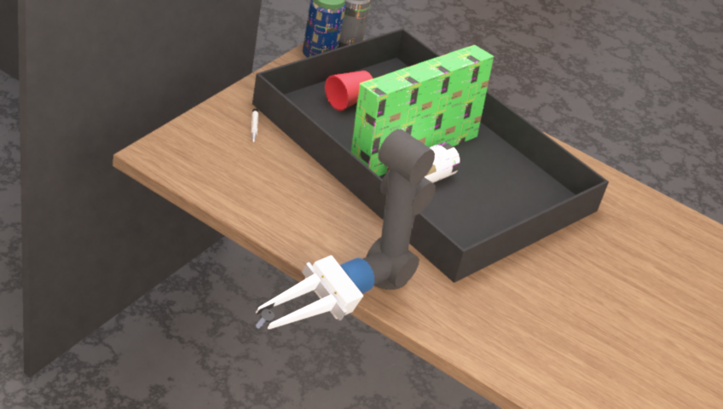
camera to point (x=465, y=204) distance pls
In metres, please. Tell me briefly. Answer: Maybe 2.21 m.
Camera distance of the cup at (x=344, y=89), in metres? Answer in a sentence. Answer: I'd say 2.41 m.
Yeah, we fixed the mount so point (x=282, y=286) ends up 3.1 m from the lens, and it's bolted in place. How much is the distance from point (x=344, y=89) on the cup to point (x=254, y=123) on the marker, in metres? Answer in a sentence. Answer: It comes to 0.23 m.
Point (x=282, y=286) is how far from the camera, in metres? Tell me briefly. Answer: Using the given value, 3.1 m.
